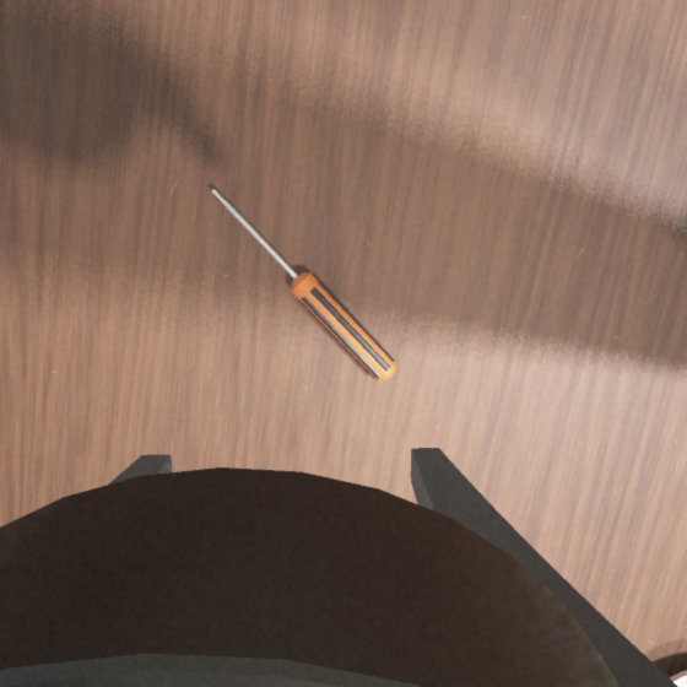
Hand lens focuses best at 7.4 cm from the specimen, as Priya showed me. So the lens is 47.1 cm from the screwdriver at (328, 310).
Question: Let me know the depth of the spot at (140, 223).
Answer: The camera is 47.5 cm from the spot at (140, 223).

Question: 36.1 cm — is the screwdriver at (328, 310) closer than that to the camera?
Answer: No

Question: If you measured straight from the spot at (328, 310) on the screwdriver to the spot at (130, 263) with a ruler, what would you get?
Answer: I get 16.3 cm.

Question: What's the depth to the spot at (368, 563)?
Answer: Depth: 5.9 cm.

